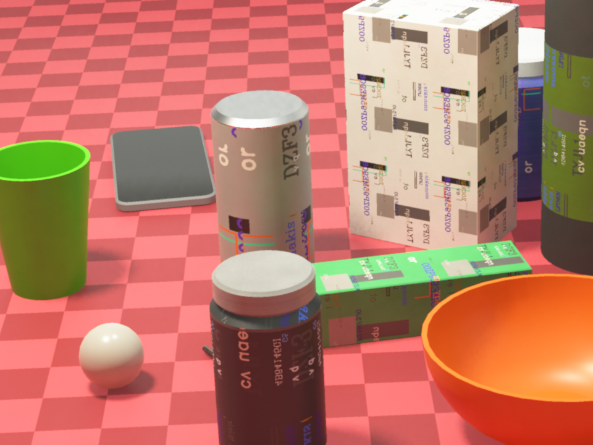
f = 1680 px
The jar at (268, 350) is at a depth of 89.4 cm.
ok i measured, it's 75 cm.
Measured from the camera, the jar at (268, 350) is 75 cm away.
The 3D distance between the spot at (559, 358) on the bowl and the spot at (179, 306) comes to 22.3 cm.
